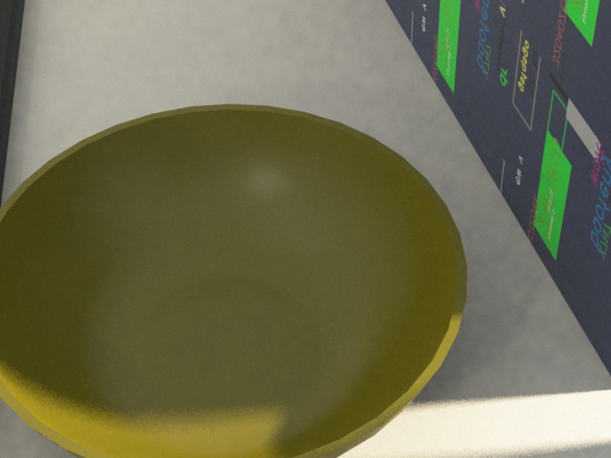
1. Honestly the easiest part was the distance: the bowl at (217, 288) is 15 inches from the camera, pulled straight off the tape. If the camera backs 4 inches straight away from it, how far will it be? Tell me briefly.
Going by the figure you gave, it's 19 inches.
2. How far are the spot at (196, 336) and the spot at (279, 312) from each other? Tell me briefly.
1 inch
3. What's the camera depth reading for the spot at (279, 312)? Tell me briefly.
It's 14.7 inches away.
